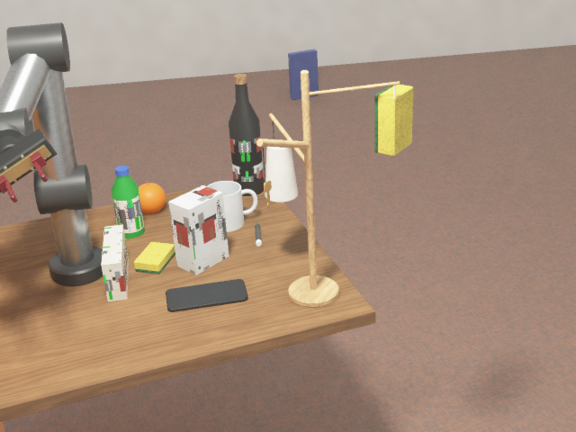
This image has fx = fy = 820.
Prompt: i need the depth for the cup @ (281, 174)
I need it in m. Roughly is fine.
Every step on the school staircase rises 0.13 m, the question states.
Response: 1.6

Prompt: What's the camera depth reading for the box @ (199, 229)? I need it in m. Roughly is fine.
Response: 1.7

